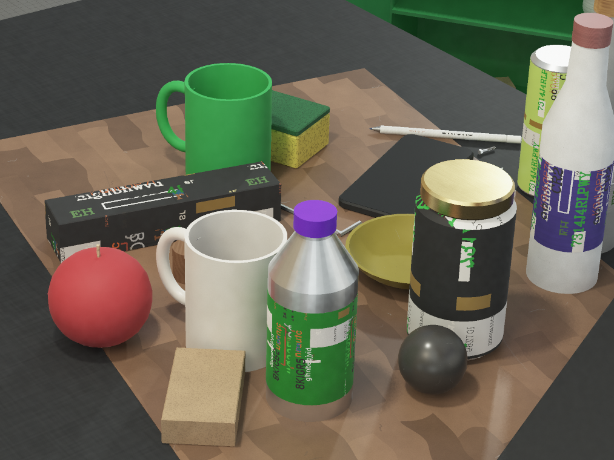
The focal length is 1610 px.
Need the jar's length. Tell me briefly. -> About 129 mm, I think.
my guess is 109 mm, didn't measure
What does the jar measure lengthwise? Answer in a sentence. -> It's about 129 mm long.
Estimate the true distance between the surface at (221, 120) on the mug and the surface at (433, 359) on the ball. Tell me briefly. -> Estimated: 337 mm.
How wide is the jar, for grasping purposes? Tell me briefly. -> 74 mm, roughly.
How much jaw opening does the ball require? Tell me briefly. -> Around 51 mm across.
